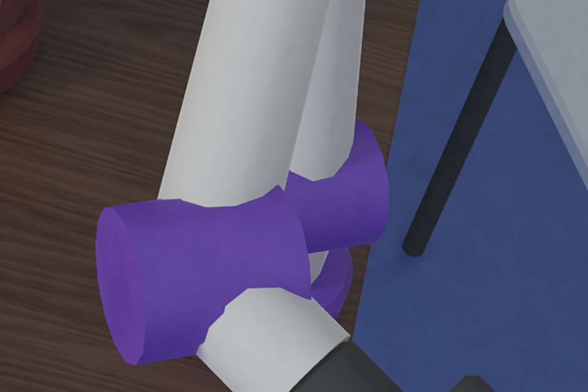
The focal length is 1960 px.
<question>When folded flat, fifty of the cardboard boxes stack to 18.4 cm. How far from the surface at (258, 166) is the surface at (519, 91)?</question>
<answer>Somewhere around 173.2 cm.</answer>
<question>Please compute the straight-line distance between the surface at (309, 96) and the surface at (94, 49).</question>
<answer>Straight line: 27.1 cm.</answer>
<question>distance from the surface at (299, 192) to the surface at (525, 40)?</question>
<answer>It comes to 97.5 cm.</answer>
